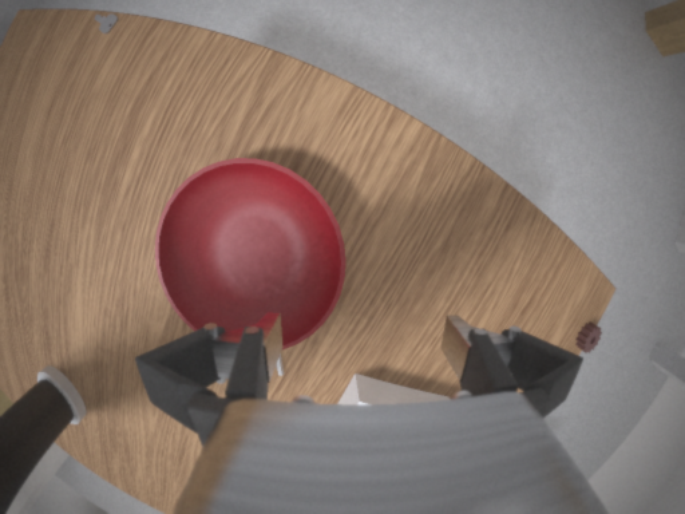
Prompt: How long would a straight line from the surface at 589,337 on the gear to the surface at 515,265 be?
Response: Somewhere around 151mm.

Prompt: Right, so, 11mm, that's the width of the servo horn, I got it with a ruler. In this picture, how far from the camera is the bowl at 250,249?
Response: The camera is 201mm from the bowl at 250,249.

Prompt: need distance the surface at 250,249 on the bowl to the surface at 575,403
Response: roughly 2437mm

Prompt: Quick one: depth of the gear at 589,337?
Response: Around 230mm.

